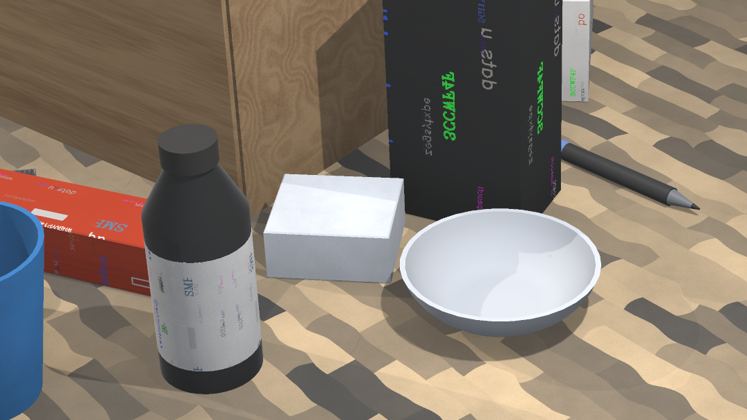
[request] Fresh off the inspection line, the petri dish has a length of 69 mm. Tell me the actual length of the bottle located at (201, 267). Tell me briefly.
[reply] Roughly 146 mm at its longest.
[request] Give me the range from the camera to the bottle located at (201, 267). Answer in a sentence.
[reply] The depth is 897 mm.
